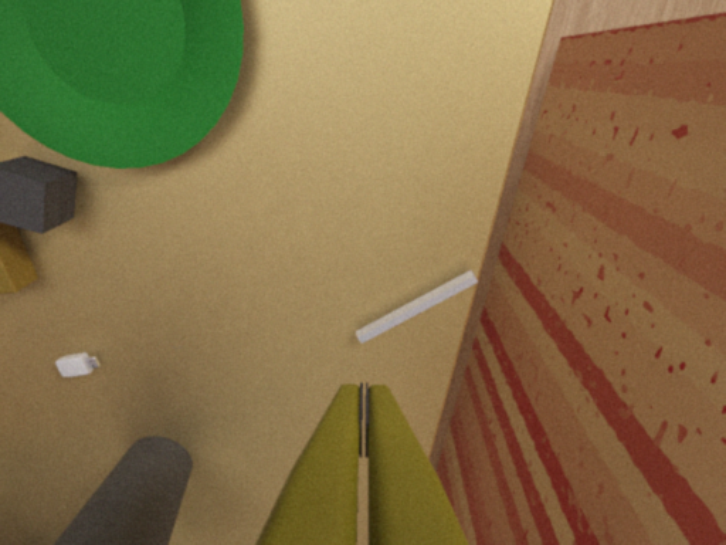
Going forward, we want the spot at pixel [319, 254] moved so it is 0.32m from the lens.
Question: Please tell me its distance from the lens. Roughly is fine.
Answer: Maybe 0.28m.

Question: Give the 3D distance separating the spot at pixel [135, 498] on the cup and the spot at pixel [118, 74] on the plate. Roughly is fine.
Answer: They're about 0.25m apart.

